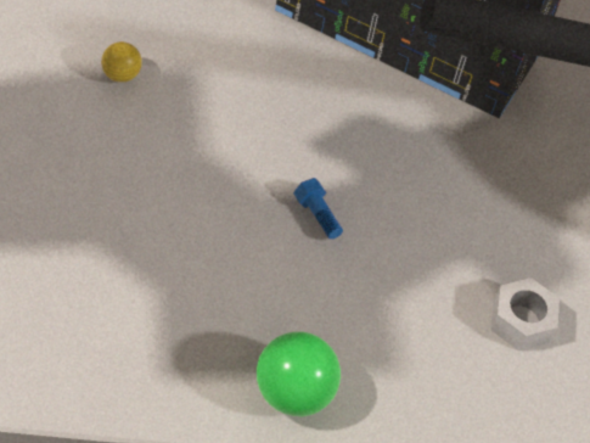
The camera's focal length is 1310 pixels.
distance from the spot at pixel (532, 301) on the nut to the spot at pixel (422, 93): 16 cm
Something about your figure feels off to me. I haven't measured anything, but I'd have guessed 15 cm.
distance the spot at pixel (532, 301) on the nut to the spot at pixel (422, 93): 16 cm
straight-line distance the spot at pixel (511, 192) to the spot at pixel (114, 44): 25 cm
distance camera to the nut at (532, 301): 73 cm
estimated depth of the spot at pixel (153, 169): 76 cm
